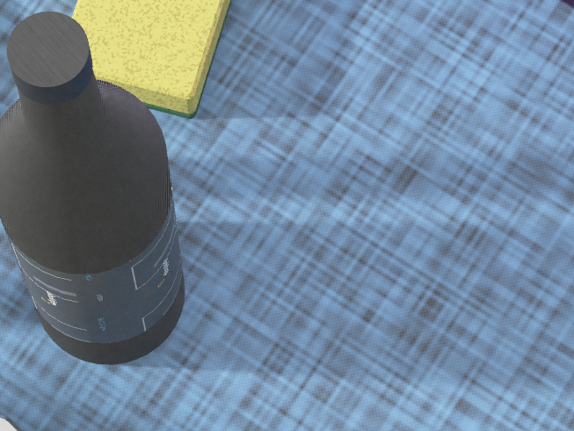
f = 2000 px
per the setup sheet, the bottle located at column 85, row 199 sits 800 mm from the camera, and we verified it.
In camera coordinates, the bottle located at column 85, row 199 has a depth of 800 mm.
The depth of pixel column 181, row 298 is 991 mm.
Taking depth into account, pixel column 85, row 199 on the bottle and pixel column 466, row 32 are 324 mm apart.
